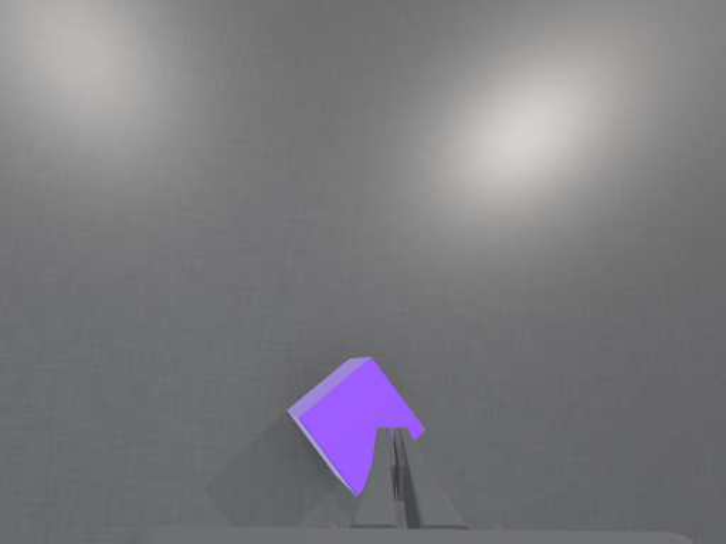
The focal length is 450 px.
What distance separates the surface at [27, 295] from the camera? The depth is 0.22 metres.
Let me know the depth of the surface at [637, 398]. Looks like 0.306 metres.
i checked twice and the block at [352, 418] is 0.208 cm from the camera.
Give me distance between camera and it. That 0.208 cm doesn't fit this picture. I'd estimate 0.208 metres.
